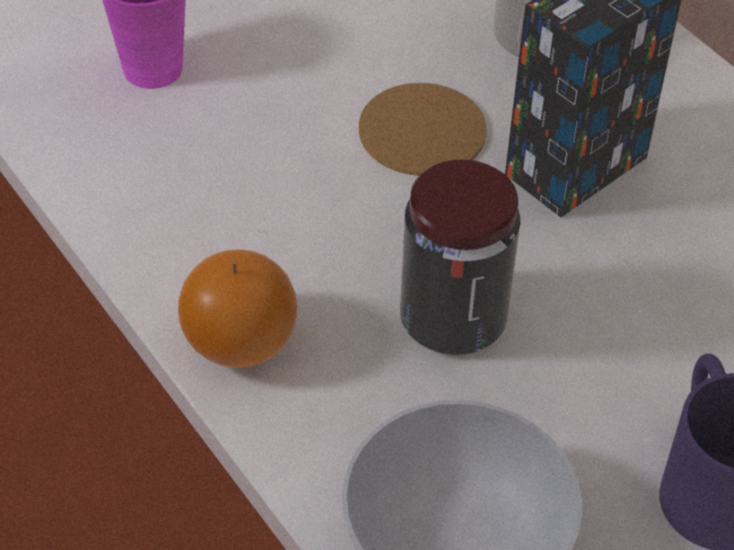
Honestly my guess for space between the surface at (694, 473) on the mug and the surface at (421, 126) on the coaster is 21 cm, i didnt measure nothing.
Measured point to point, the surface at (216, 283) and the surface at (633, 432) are 29.1 cm apart.
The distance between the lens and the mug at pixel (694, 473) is 92.6 cm.
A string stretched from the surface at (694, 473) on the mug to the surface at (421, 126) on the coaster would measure 39.1 cm.
